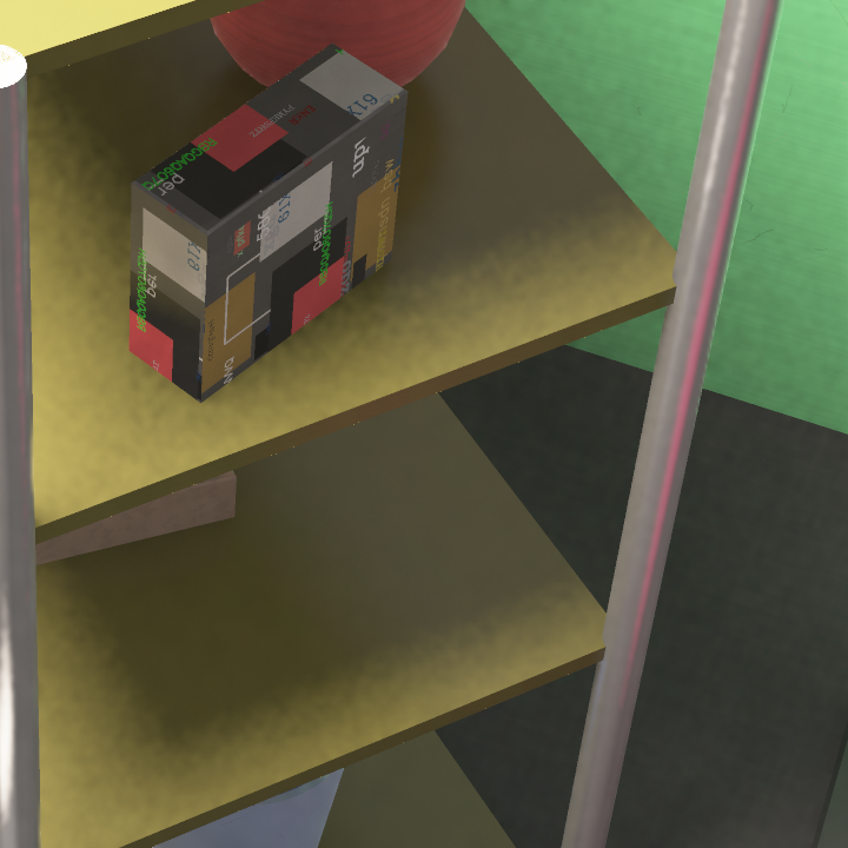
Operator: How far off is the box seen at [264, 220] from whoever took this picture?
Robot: Close to 35.8 inches.
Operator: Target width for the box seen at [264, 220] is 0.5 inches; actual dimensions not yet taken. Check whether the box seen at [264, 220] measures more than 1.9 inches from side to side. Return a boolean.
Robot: True
